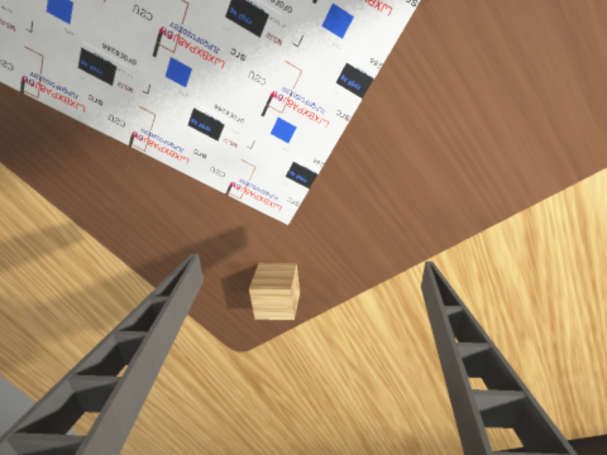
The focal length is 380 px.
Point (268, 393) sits 38 cm from the camera.
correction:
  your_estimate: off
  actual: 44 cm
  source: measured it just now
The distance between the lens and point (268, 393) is 44 cm.
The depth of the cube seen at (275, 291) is 31 cm.
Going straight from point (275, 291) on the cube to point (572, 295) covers 26 cm.
